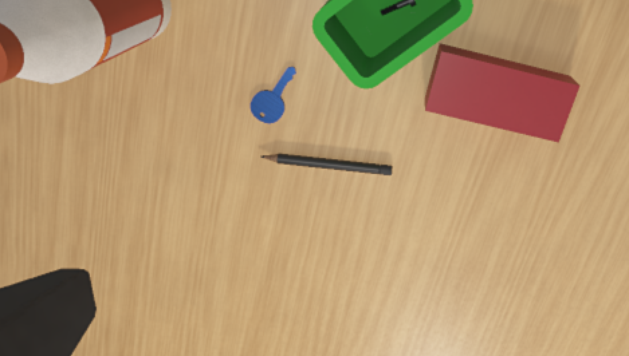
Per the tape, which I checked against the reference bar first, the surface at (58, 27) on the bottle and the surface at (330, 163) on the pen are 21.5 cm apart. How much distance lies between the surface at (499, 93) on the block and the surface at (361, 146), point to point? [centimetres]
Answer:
11.9 cm
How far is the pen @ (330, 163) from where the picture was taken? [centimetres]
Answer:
47.1 cm
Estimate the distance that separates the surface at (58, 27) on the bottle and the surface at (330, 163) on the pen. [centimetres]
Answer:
21.5 cm
